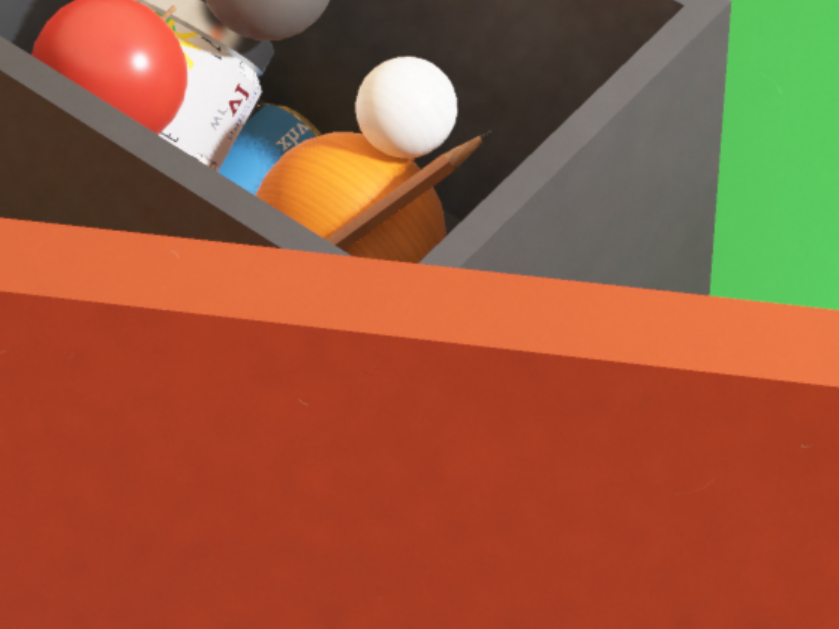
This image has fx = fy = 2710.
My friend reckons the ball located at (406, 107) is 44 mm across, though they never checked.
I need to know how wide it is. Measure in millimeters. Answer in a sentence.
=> I'd put it at 41 mm.
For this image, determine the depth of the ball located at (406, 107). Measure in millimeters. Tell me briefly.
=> 1086 mm.
